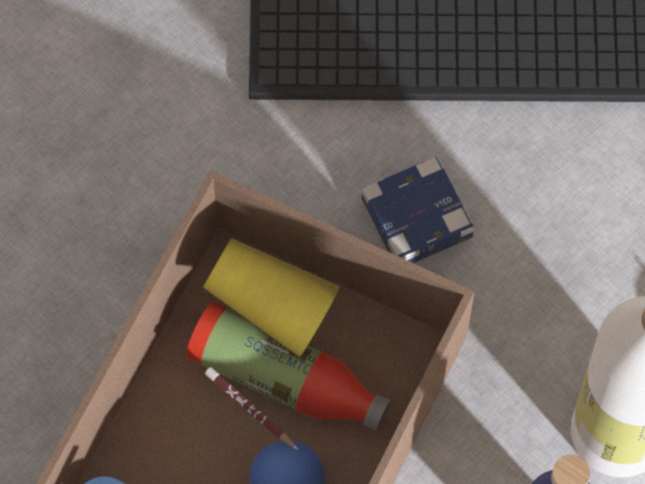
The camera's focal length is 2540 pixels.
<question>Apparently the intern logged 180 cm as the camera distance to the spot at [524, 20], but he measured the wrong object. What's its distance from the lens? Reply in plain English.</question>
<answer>The camera is separated from the spot at [524, 20] by 243 cm.</answer>
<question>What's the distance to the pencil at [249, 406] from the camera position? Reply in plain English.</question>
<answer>The z-distance from the camera to the pencil at [249, 406] is 224 cm.</answer>
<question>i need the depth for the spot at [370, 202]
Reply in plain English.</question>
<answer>Relative to the camera, the spot at [370, 202] sits at a depth of 235 cm.</answer>
